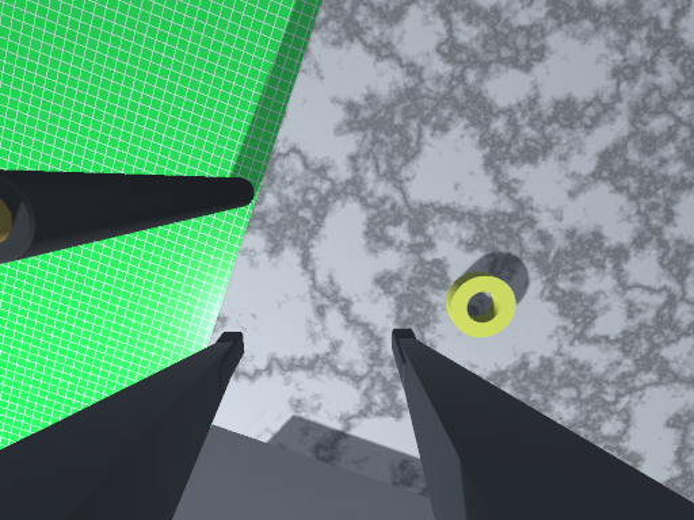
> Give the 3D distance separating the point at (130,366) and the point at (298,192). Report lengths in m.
That's roughly 1.234 metres.
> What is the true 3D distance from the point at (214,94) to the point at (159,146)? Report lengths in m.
They're about 0.234 metres apart.
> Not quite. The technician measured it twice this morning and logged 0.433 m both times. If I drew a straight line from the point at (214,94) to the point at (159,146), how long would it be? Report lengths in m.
That's given as 0.433 metres.
